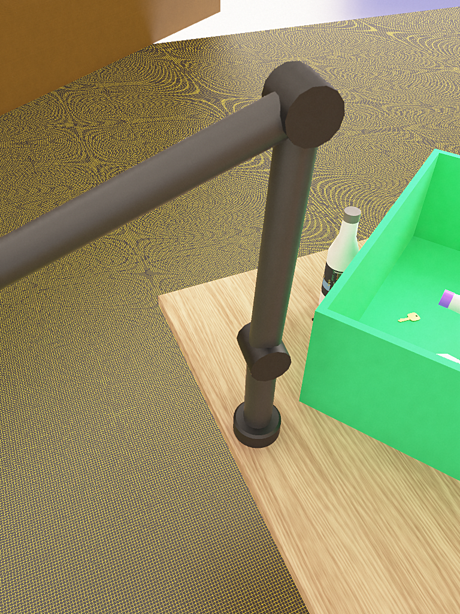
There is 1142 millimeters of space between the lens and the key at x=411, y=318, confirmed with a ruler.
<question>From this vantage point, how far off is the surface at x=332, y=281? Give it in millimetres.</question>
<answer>1095 mm.</answer>
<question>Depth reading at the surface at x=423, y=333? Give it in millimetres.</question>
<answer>That's 1114 mm.</answer>
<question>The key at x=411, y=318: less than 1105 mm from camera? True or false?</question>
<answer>false</answer>
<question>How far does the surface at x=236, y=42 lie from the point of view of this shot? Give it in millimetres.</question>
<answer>5228 mm from the camera.</answer>
